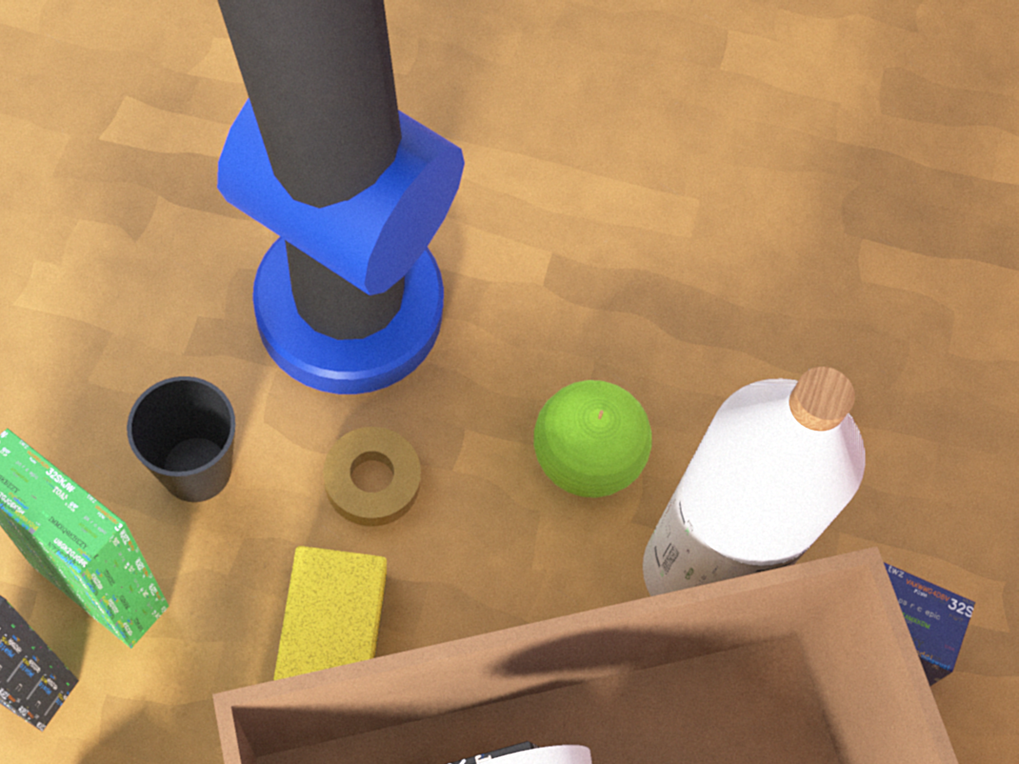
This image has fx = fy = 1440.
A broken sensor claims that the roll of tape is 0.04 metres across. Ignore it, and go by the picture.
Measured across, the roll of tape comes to 0.07 metres.
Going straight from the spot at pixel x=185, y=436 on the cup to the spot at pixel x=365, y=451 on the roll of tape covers 0.13 metres.
